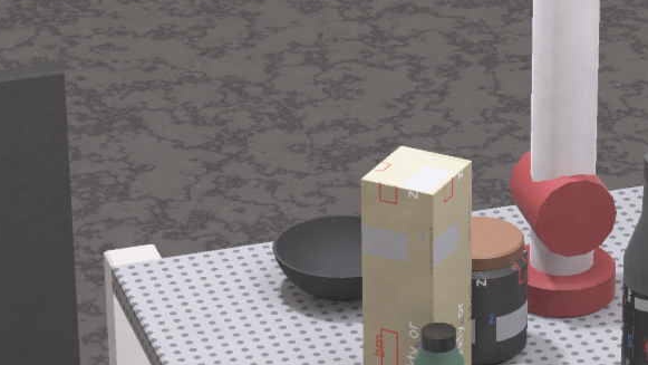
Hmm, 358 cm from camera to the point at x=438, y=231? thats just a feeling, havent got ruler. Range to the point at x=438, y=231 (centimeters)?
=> 263 cm
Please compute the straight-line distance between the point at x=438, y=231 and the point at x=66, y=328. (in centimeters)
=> 157 cm
